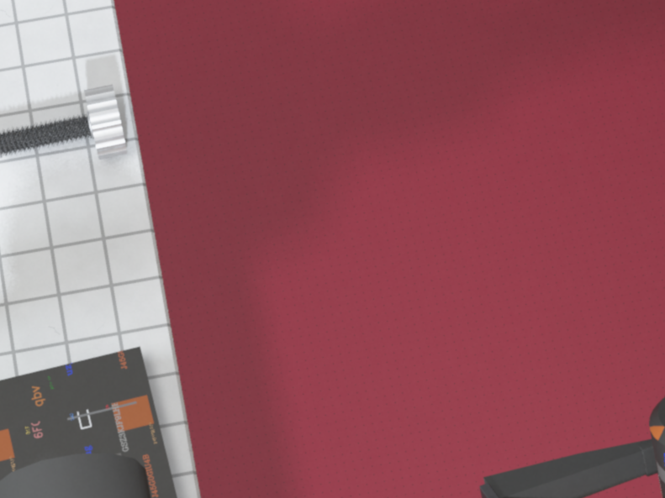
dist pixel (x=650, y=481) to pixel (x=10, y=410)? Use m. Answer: ~0.94 metres
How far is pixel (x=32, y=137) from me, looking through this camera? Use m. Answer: ~1.82 metres
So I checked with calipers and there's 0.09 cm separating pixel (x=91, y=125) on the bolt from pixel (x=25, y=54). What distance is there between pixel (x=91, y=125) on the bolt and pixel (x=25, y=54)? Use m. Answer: I think there's been a mix-up: it looks like 0.09 metres, not 0.09 cm.
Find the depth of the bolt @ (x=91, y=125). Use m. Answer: ~1.82 metres
